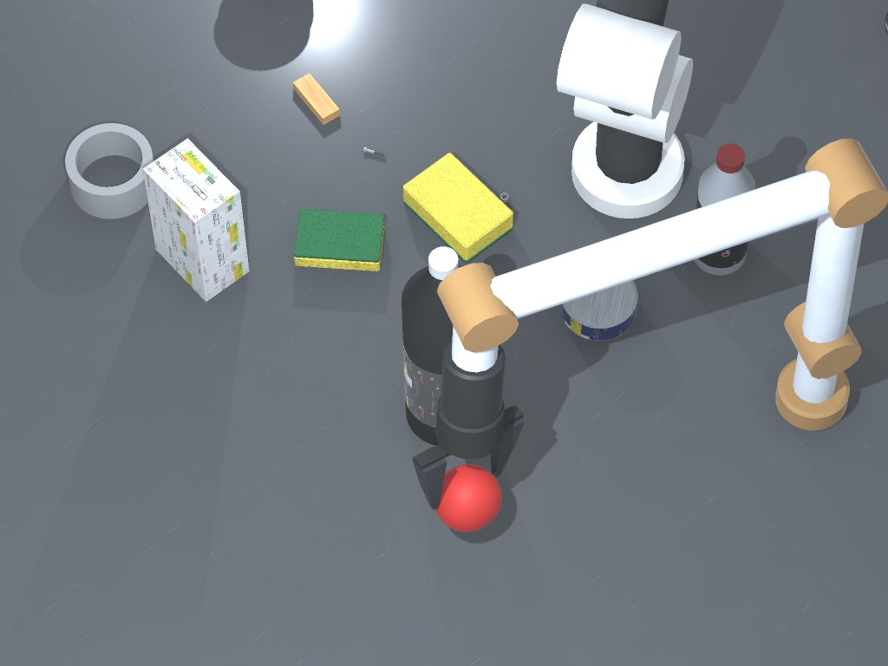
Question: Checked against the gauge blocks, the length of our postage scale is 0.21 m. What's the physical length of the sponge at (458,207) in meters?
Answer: 0.12 m

